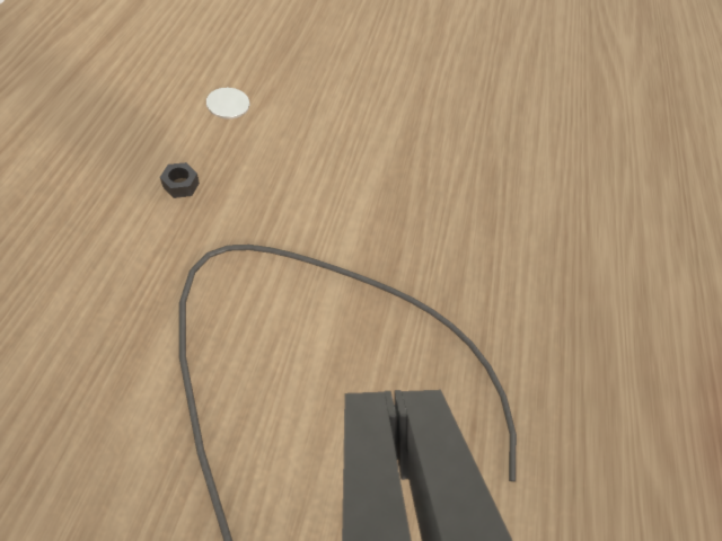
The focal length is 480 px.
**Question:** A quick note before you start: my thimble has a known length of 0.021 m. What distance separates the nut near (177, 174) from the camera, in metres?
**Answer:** ~0.253 meters

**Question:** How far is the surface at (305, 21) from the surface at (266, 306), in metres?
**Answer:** ~0.223 meters

